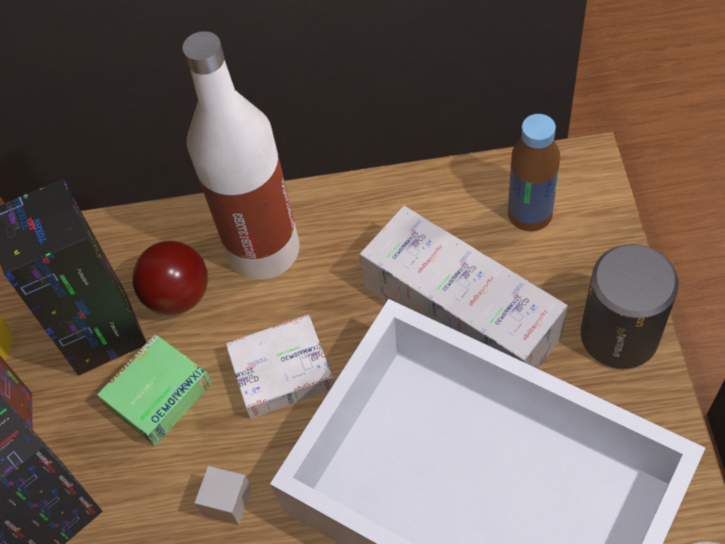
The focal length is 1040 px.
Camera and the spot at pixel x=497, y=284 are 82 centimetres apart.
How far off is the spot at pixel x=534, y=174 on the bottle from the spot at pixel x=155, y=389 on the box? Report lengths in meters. about 0.348 m
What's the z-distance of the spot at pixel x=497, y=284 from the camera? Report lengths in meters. 0.82 m
